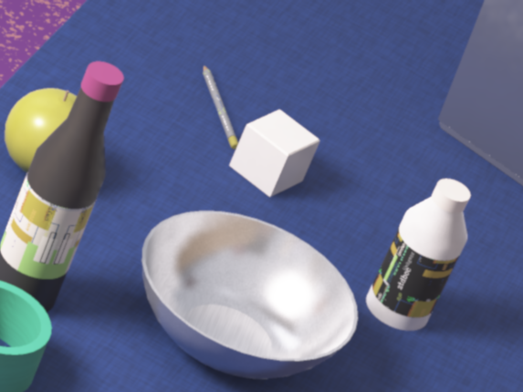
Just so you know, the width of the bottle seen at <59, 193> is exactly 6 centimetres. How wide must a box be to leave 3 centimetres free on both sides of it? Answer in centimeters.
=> 12
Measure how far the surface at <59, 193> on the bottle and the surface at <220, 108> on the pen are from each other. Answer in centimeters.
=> 44
